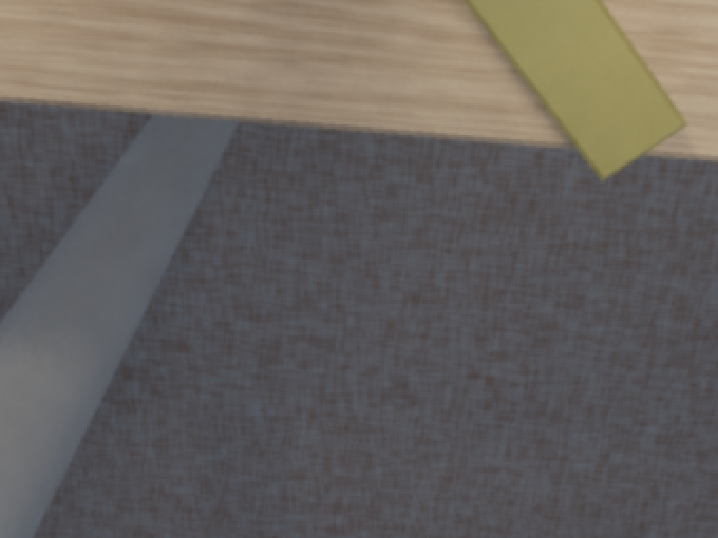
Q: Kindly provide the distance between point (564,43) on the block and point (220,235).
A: They're about 114.4 centimetres apart.
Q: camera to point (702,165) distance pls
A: The camera is 120.7 centimetres from point (702,165).
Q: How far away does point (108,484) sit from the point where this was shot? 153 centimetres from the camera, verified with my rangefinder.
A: 153 centimetres from the camera.
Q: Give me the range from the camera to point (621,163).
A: 19.1 centimetres.
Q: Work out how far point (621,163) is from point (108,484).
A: Straight line: 145.2 centimetres.
